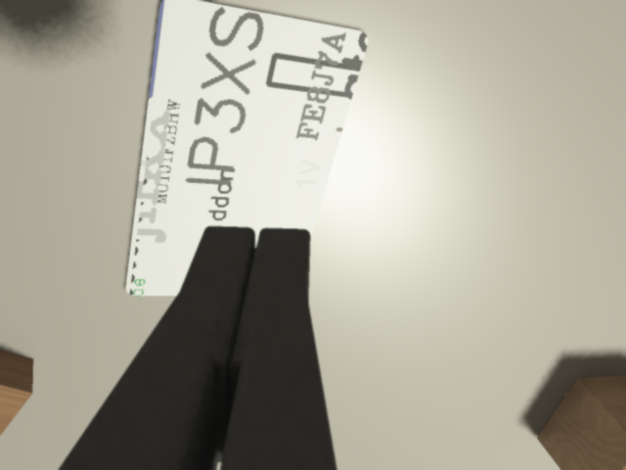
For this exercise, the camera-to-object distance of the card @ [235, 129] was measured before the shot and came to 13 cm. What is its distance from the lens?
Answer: 13 cm
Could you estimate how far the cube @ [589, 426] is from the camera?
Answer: 23 cm
